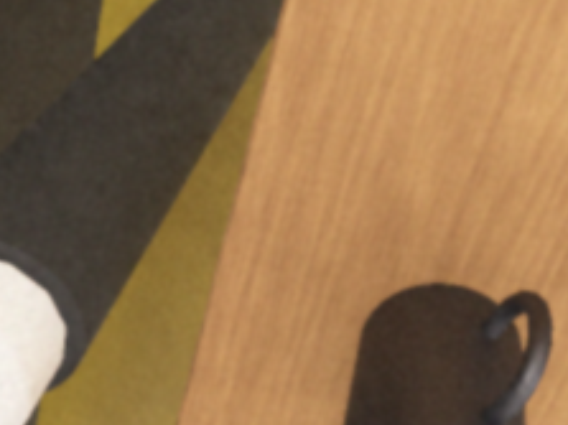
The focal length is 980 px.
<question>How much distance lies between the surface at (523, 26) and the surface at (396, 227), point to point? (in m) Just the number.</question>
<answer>0.105</answer>
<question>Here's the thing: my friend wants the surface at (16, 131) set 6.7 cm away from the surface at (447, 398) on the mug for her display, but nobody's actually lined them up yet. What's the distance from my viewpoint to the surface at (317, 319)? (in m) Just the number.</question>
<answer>0.459</answer>
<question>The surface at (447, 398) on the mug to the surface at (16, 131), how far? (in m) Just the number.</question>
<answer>0.7</answer>
